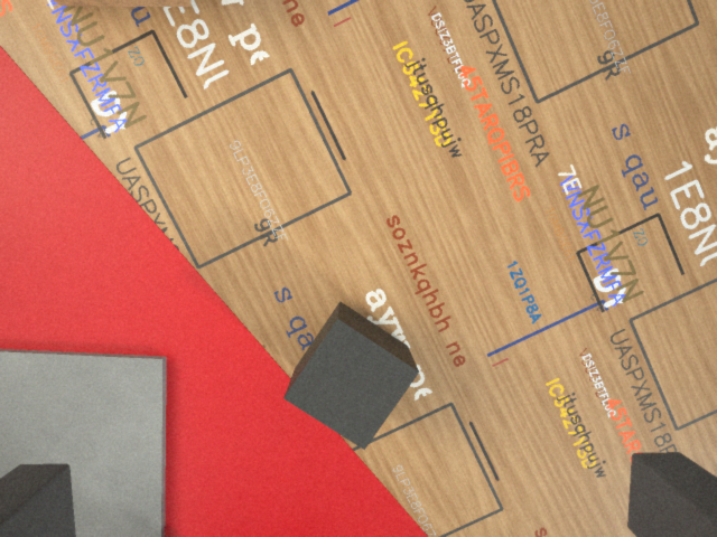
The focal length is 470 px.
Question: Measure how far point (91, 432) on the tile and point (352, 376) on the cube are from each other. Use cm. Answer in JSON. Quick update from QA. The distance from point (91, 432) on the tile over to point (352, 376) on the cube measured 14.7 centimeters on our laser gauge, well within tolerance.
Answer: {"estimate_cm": 14.7}

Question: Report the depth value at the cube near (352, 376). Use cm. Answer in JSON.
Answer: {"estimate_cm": 20.6}

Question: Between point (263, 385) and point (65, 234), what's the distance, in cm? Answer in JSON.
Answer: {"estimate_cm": 12.7}

